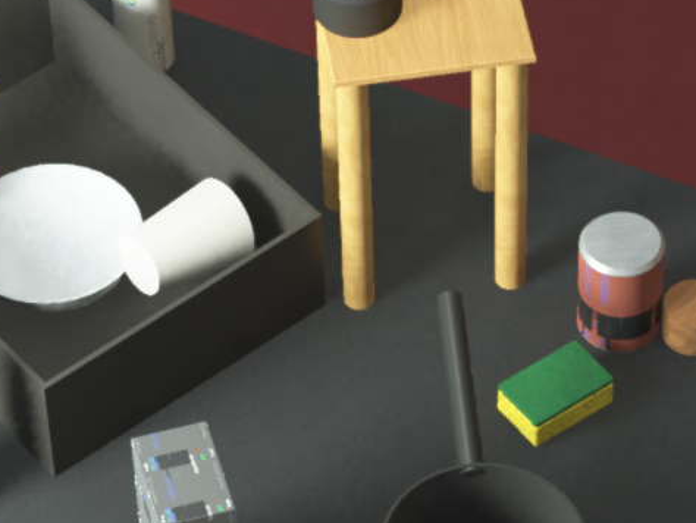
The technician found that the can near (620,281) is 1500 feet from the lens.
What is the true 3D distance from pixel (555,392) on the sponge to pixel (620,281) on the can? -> 0.4 feet
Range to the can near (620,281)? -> I think there's been a mix-up: it looks like 11.7 feet, not 1500 feet.
